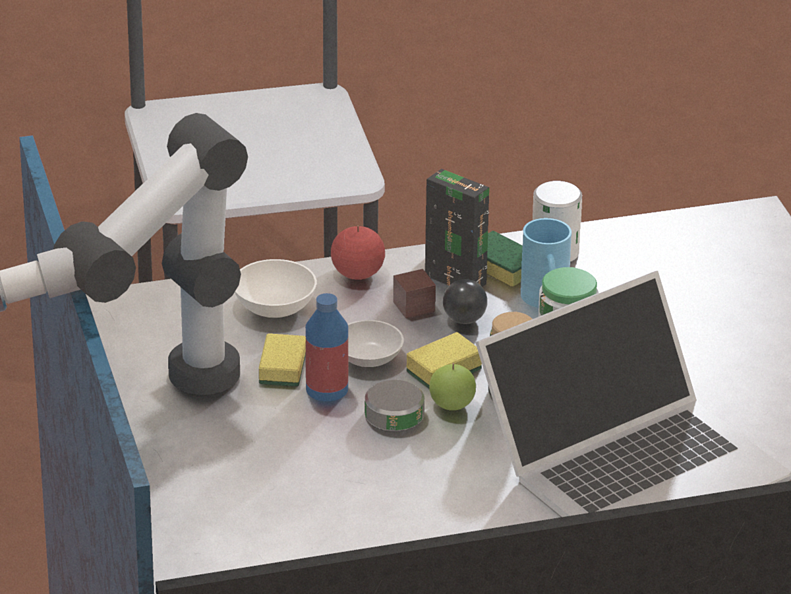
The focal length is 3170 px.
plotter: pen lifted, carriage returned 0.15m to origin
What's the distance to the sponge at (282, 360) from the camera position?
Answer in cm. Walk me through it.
Actual span ≈ 6.2 cm
Opposite edges: (261, 358), (304, 361)
Span in pixels = √((304 - 261)² + (361 - 358)²) = 43 px
Distance from the camera = focal length × actual span / span in pixels = 3170 × 6.2 / 43 = 457.1 cm
